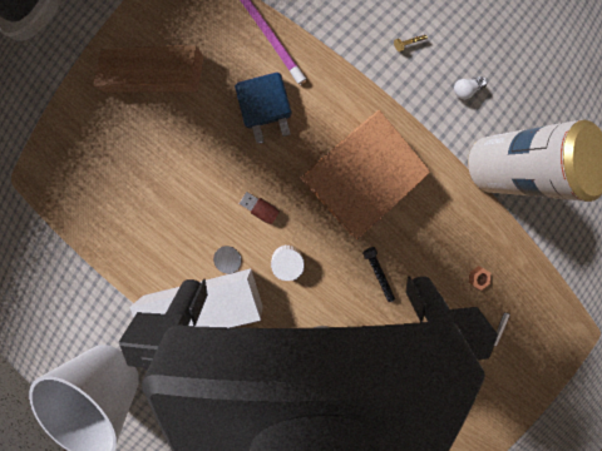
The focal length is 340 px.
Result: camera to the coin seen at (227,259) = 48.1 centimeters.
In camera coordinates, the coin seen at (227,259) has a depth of 48.1 centimeters.
